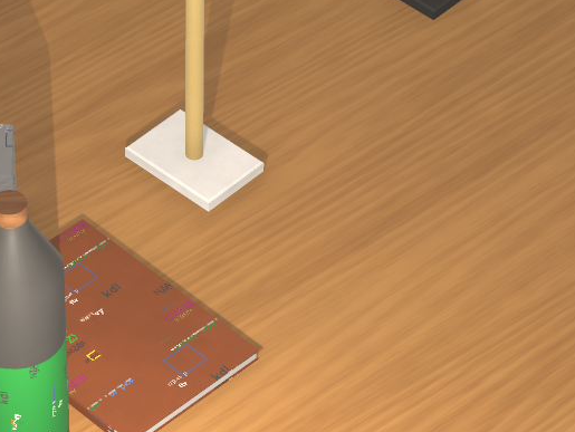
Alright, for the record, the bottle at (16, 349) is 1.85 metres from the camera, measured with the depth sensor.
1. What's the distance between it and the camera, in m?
1.85 metres.
